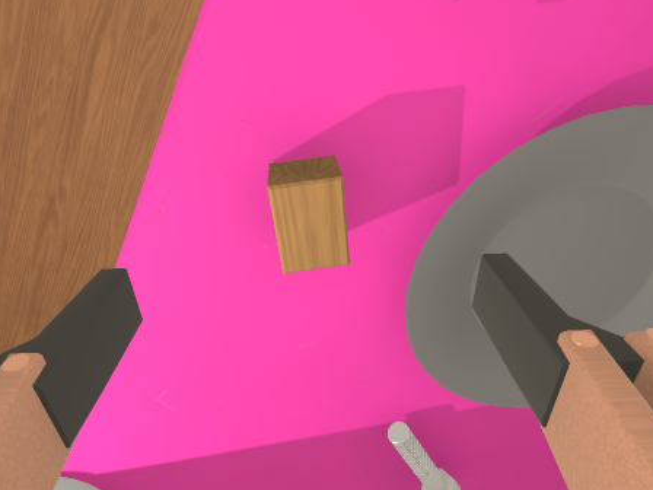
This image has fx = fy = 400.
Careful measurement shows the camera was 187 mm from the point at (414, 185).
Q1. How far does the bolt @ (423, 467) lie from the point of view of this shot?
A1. 269 mm

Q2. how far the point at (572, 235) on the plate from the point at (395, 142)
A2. 106 mm

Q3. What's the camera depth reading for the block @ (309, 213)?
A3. 157 mm

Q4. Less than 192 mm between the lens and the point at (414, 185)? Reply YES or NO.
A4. YES

